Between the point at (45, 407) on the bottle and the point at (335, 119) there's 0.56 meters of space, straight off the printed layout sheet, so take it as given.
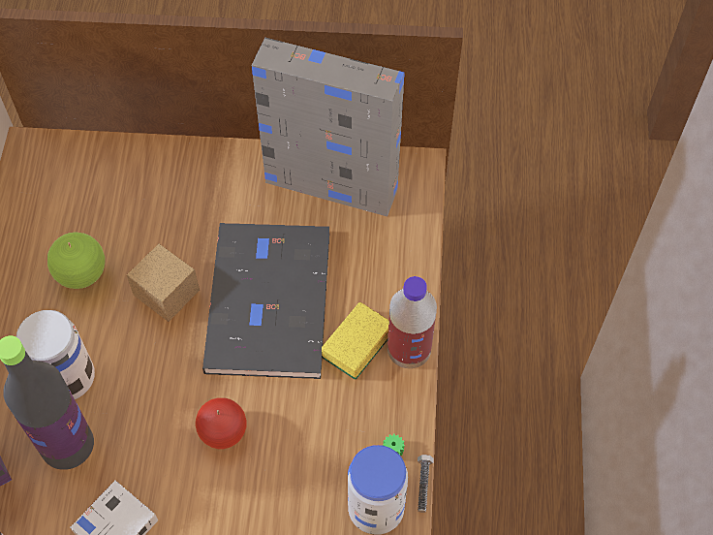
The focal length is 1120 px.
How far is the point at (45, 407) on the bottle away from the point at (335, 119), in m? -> 0.56 meters.
